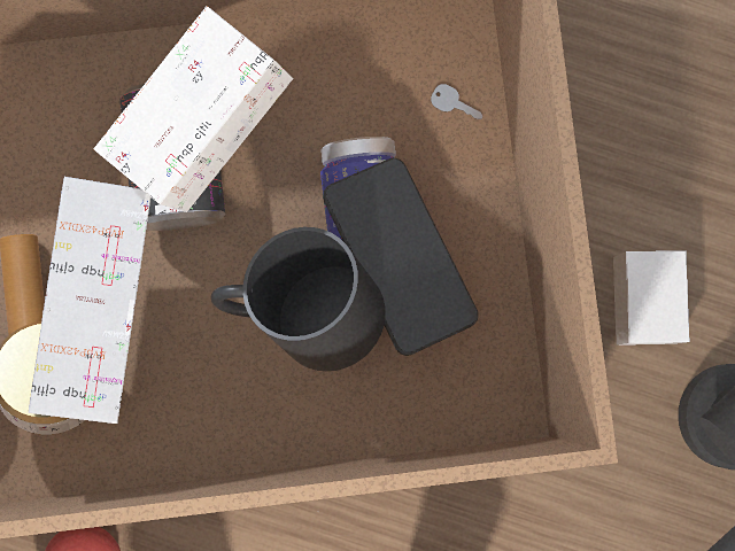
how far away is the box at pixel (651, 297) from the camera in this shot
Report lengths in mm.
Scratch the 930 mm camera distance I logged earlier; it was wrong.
About 1080 mm from the camera.

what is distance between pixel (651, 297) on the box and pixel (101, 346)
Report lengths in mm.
My estimate is 436 mm.

